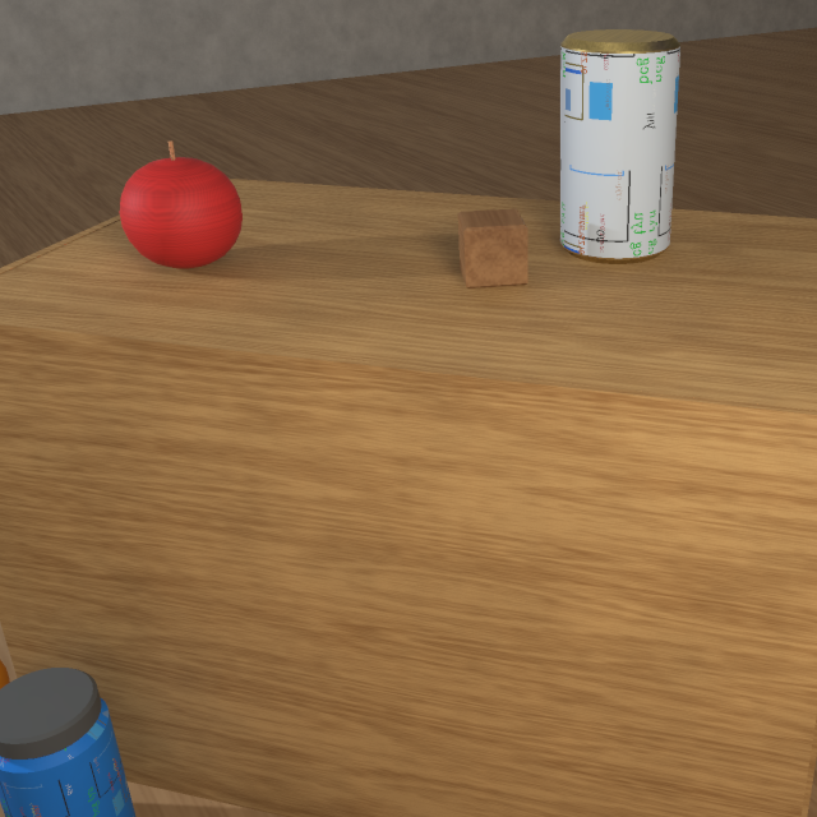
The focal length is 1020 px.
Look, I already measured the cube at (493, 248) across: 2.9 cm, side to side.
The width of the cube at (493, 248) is 2.9 cm.
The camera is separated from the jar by 44.2 cm.
